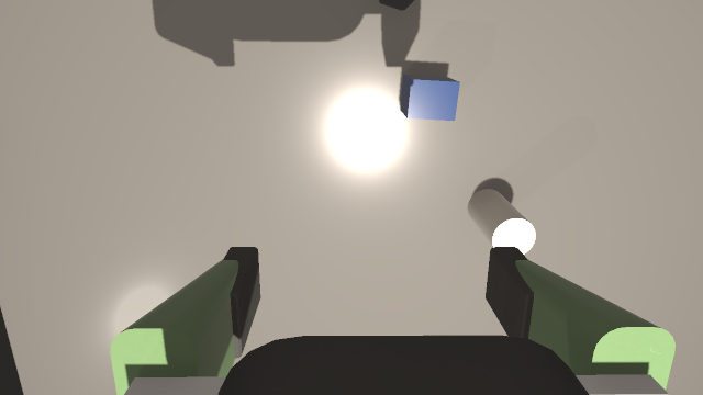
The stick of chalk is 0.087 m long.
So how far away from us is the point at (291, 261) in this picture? Roughly 0.353 m.
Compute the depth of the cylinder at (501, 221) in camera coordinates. Roughly 0.289 m.
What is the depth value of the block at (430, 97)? Roughly 0.283 m.
